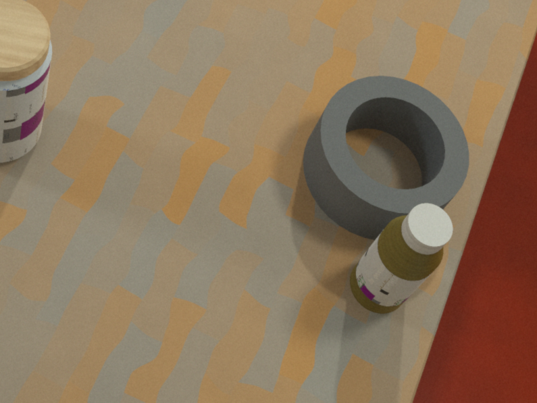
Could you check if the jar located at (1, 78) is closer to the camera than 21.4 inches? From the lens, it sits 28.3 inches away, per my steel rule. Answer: no
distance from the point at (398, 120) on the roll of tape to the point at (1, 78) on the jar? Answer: around 13.2 inches
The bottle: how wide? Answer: around 1.7 inches
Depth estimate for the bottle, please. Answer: around 29.6 inches
